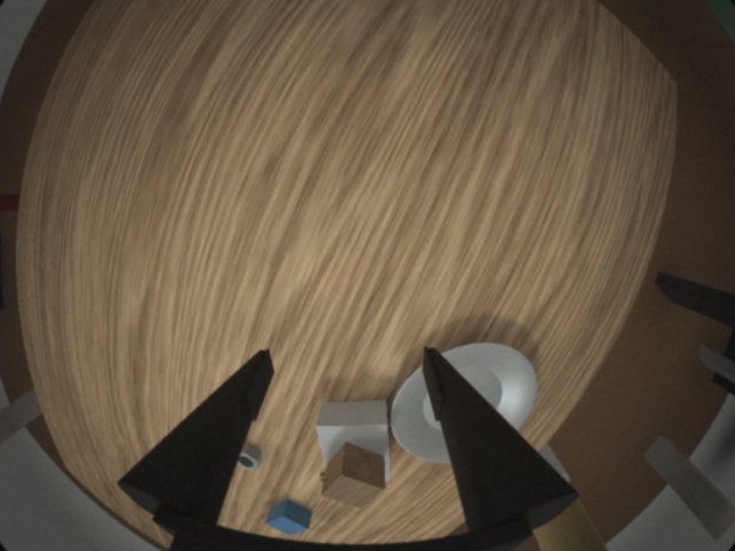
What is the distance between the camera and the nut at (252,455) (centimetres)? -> 27 cm
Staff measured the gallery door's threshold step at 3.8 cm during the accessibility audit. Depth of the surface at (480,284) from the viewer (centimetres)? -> 23.6 cm
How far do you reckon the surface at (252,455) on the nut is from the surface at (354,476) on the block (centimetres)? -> 15.5 cm
